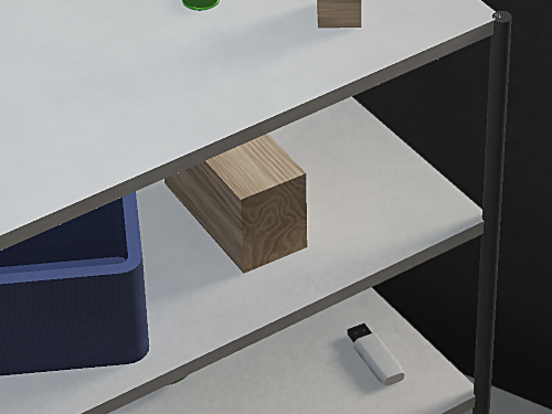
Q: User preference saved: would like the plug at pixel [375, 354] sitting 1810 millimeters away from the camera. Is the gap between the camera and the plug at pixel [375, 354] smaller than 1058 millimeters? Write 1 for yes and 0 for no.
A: 0
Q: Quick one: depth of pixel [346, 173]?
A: 1308 millimeters
